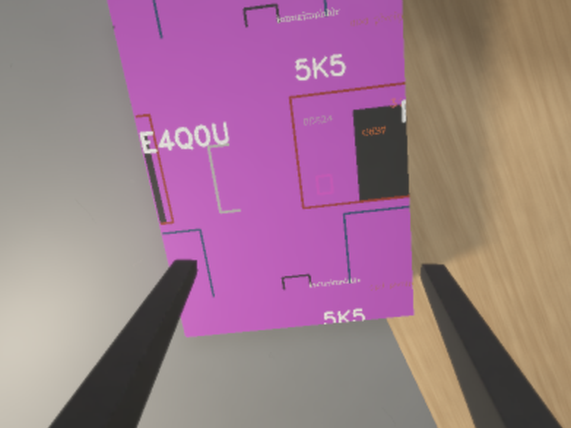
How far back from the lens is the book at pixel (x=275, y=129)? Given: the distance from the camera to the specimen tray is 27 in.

9.2 in.

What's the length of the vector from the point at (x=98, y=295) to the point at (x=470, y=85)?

9.5 in.

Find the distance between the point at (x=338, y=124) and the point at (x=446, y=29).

2.9 in.

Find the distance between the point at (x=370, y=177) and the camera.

9.5 in.

